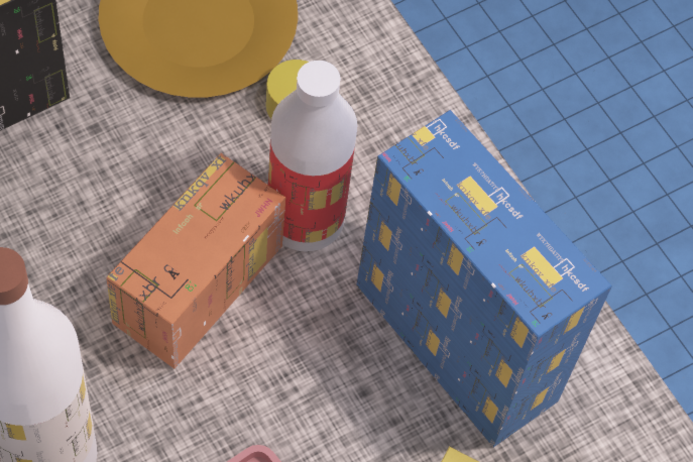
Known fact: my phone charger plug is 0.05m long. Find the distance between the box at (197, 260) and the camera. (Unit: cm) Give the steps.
True span ≈ 15.5 cm
Endpoints: (129, 335), (264, 182)
Span in the image = √((264 - 129)² + (335 - 182)²) = 204 px
Focal length ≈ 1700 px
Depth = focal length · true span / span in the image = 1700 · 15.5 / 204 = 129.2 cm
